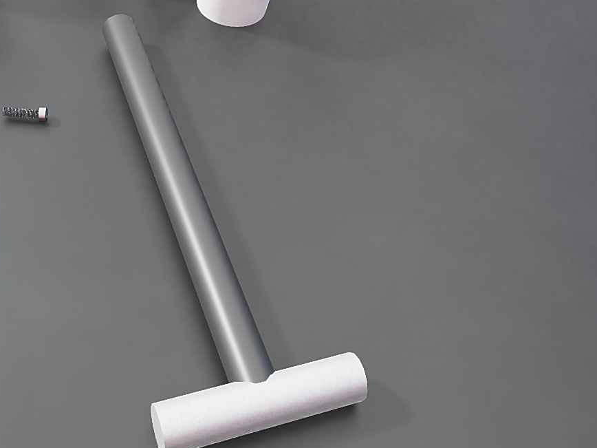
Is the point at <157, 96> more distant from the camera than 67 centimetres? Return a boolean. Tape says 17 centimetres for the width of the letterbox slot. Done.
False
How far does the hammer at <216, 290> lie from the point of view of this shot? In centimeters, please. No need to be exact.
Roughly 46 centimetres.
